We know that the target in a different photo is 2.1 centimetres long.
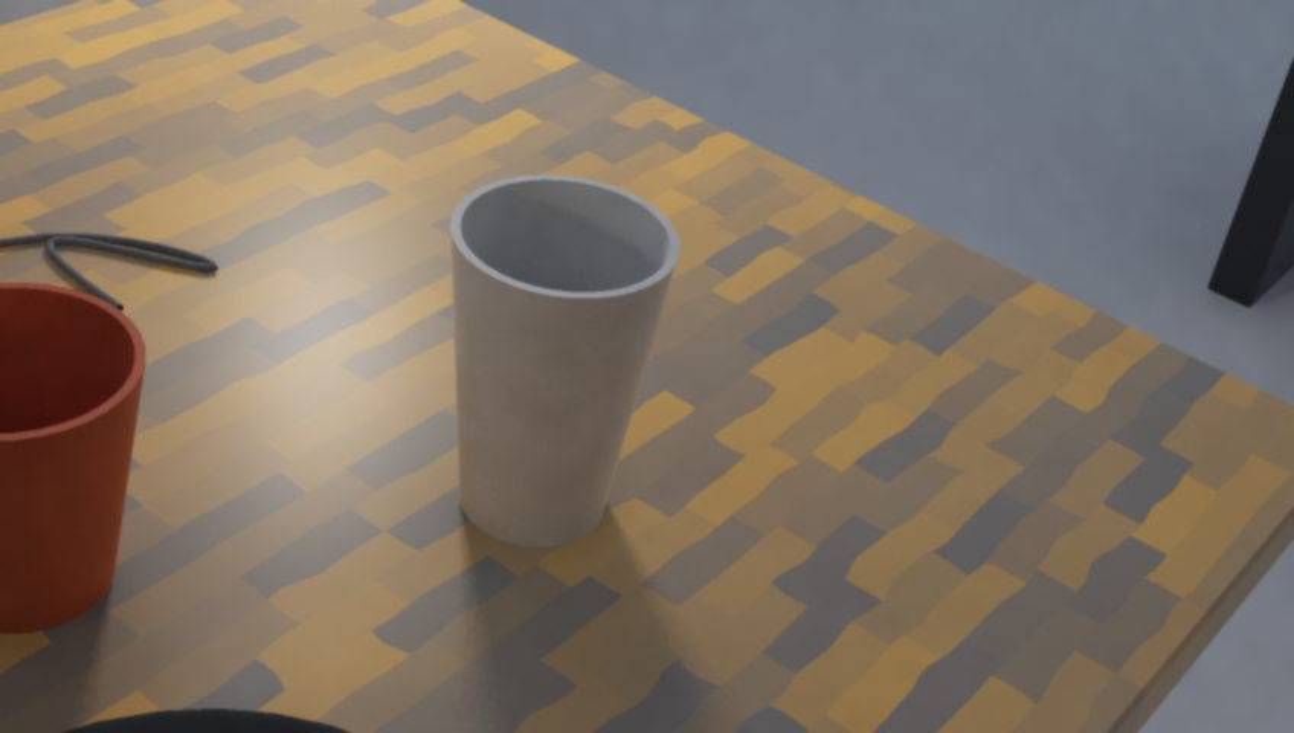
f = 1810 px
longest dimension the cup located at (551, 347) 12.3 centimetres
